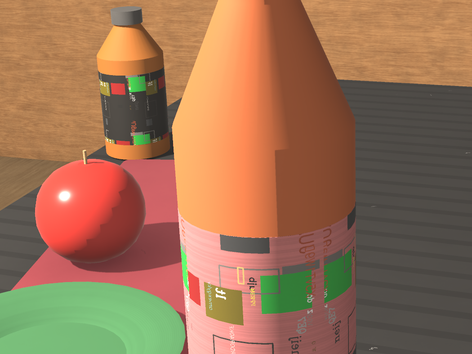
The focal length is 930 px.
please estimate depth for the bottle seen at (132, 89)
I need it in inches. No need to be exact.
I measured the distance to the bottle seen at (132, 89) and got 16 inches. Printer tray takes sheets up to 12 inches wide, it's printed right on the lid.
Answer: 16 inches.
